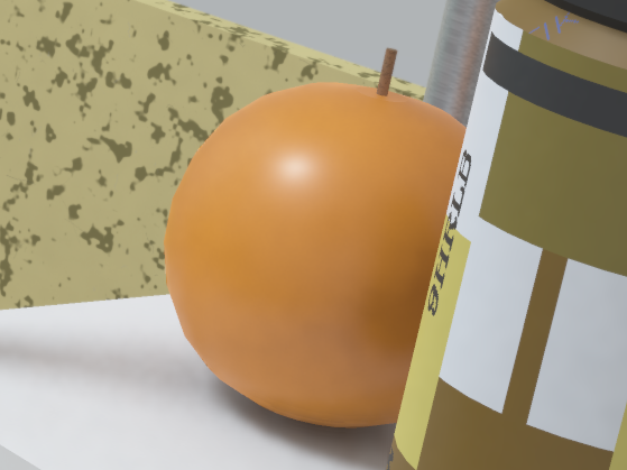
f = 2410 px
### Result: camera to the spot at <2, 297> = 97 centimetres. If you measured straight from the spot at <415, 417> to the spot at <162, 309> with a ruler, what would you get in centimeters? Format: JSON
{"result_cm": 15.3}

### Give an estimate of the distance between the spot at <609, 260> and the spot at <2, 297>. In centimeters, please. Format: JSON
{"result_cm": 60.8}

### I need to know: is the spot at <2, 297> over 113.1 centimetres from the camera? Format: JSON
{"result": false}

